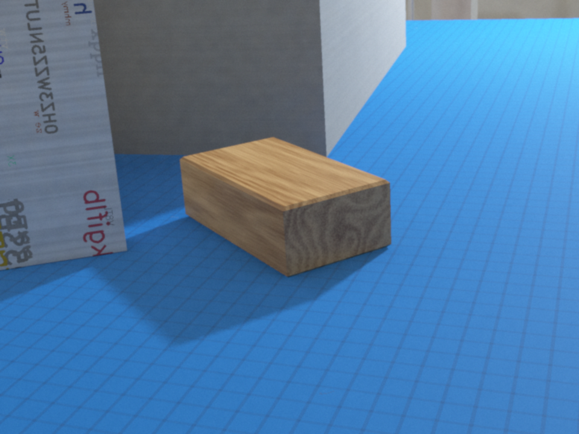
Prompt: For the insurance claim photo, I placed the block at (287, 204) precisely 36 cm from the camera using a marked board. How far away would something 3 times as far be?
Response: 108 cm

